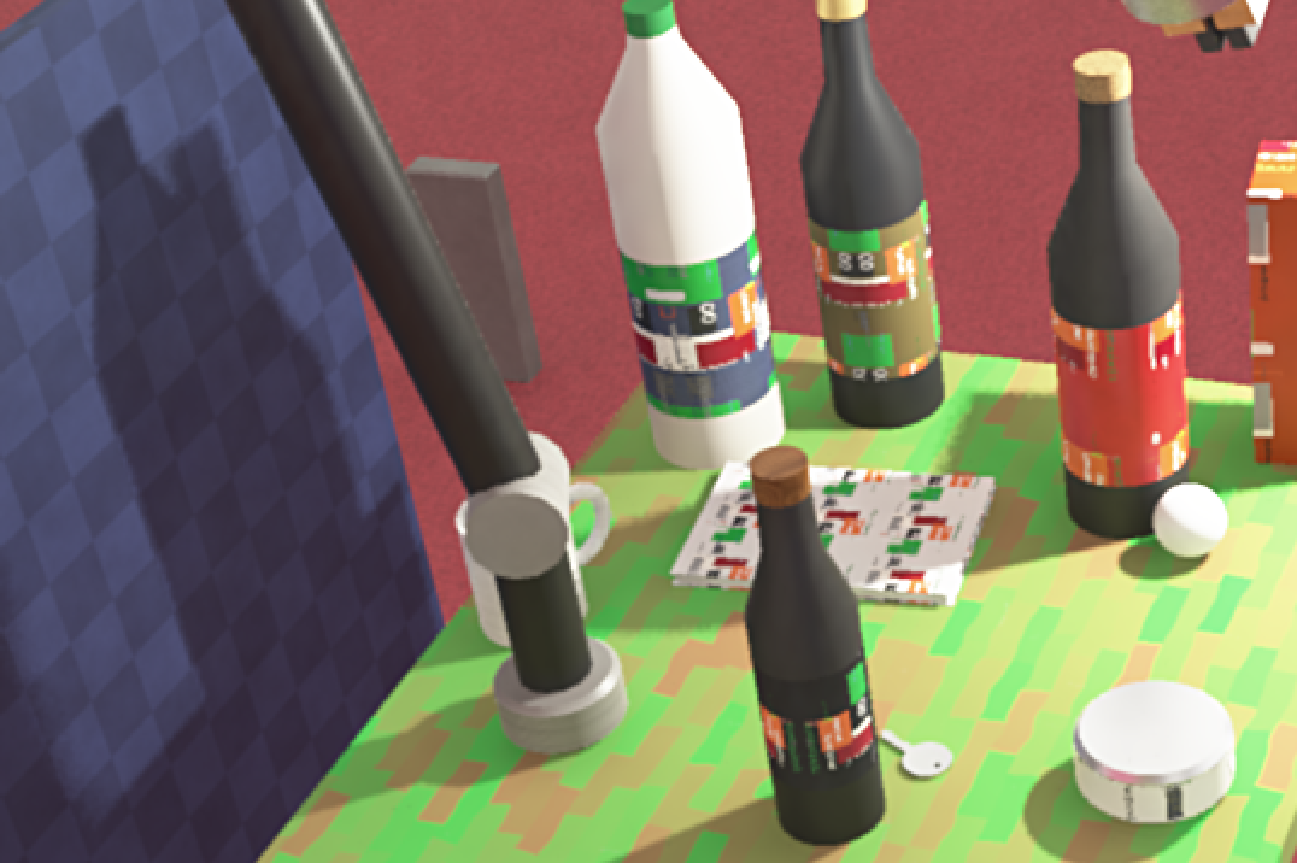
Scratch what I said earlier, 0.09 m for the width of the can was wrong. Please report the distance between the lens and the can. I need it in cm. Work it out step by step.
Actual size ≈ 8.3 cm
Opposite edges: (1074, 753), (1233, 753)
Apparent size = 1233 − 1074 = 159 px
Focal length ≈ 2610 px
Distance = focal length × actual size / apparent size = 2610 × 8.3 / 159 = 136.2 cm
